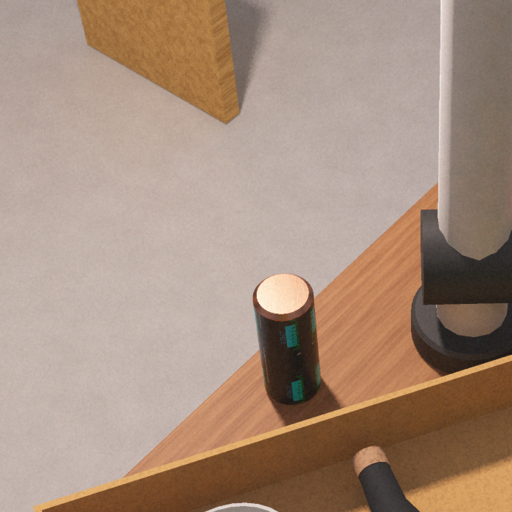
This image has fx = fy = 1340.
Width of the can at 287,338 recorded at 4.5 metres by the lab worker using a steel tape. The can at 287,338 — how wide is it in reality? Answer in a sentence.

About 0.052 metres, going by the photo. Is 4.5 metres a typo?

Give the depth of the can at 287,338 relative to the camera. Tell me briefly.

About 1.166 metres.

